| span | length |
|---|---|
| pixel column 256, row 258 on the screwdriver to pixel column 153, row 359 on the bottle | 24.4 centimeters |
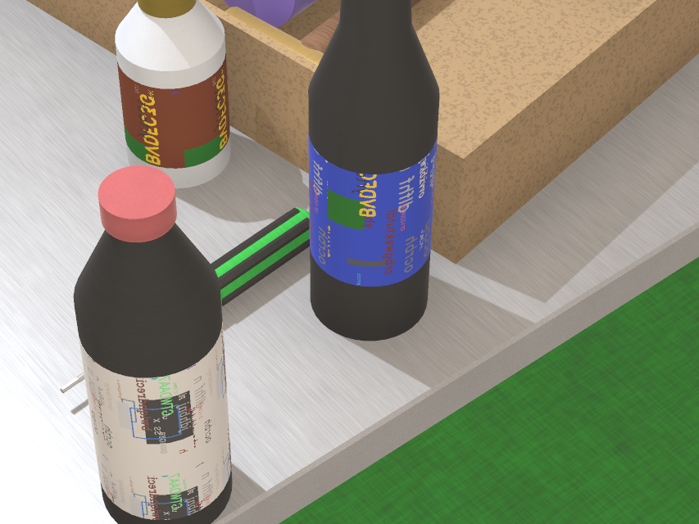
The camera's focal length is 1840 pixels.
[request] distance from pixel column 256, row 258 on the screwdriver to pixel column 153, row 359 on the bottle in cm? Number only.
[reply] 24.4
